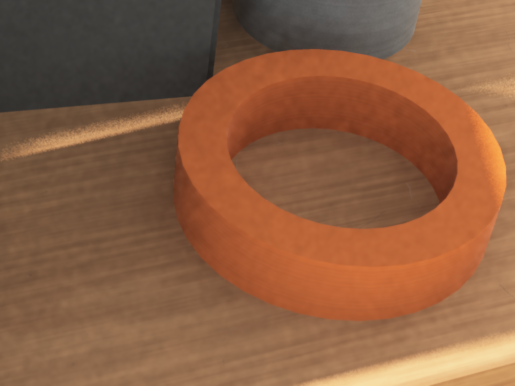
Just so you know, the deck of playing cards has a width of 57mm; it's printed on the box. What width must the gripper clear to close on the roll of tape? 103mm
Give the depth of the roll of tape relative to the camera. 352mm
